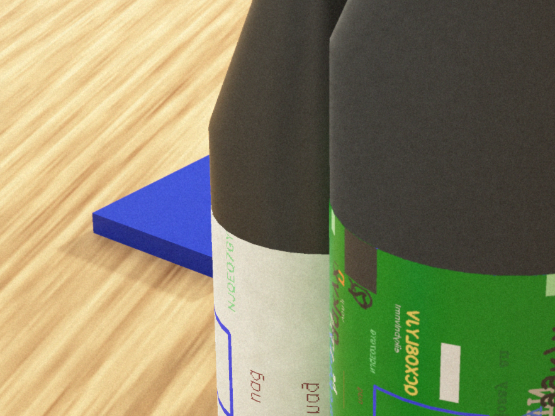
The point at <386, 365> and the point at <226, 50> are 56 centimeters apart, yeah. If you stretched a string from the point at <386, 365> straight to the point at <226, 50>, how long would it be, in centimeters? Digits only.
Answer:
56
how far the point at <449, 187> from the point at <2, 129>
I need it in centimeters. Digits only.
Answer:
51.1
